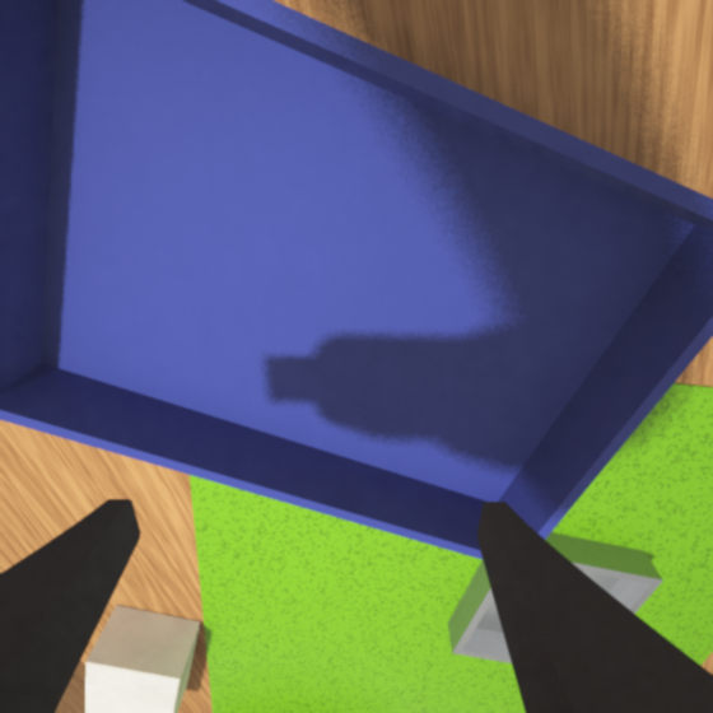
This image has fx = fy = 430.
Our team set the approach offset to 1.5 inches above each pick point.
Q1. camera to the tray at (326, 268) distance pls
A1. 6.8 inches.

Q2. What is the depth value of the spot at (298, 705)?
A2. 12.9 inches.

